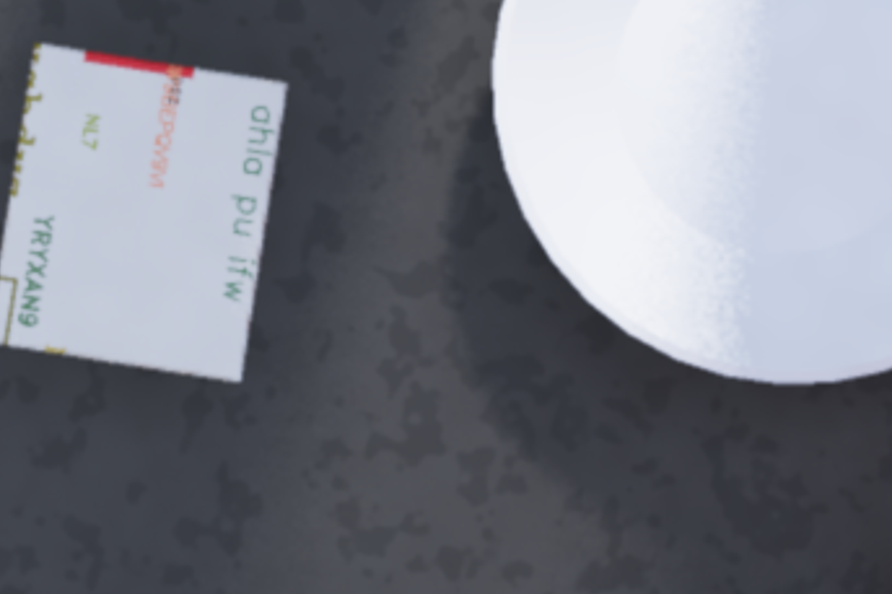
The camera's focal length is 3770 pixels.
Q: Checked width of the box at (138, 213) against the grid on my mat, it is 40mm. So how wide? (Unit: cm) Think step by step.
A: Physical size = 4.0 cm, as given
There's nothing to calculate: the width is 4.0 cm.
